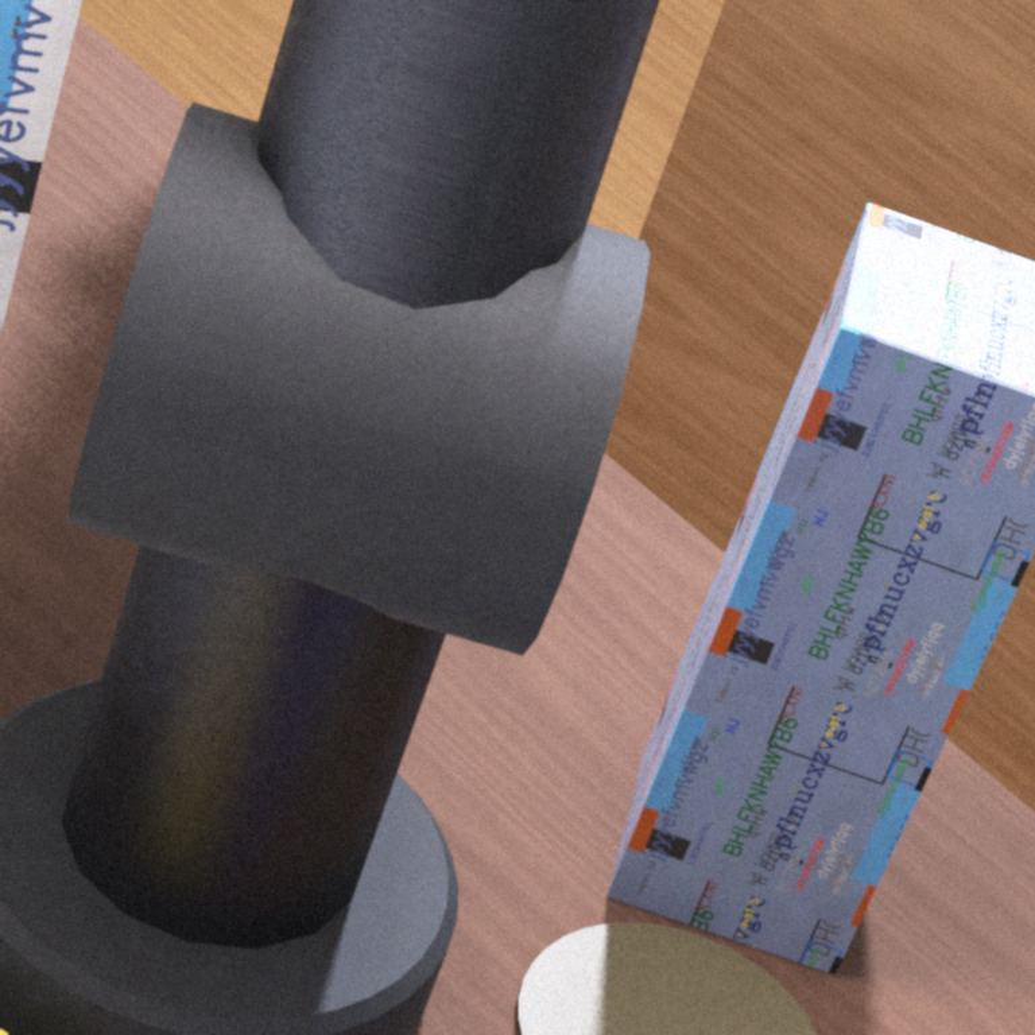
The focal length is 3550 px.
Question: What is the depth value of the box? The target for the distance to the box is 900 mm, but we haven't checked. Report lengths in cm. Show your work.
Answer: Physical span ≈ 21.7 cm
Edges: (727, 937), (1006, 252)
Span in pixels = sqrt((1006 - 727)^2 + (937 - 252)^2) = 740 px
Distance = focal length * physical span / span in pixels = 3550 * 21.7 / 740 = 104.1 cm
